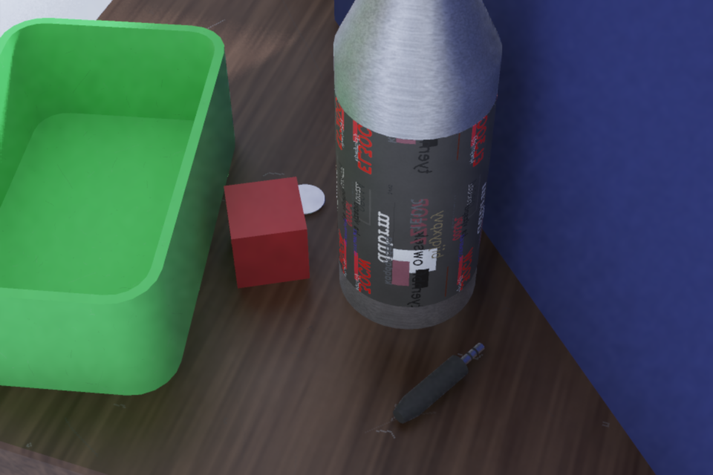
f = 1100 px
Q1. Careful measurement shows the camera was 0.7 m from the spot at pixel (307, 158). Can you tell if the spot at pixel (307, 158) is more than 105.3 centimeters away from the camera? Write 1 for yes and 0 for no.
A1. 0

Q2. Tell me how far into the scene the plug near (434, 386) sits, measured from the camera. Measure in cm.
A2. 56.7

